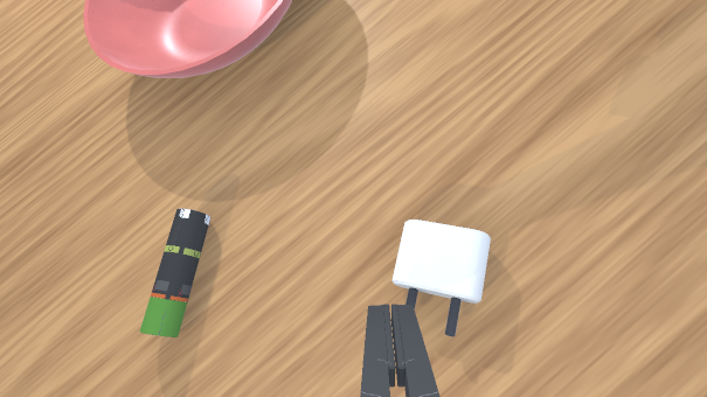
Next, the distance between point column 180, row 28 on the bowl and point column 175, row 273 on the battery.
18 centimetres
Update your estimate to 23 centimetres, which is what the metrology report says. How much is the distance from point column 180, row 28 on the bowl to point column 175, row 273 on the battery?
23 centimetres
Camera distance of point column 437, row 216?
26 centimetres
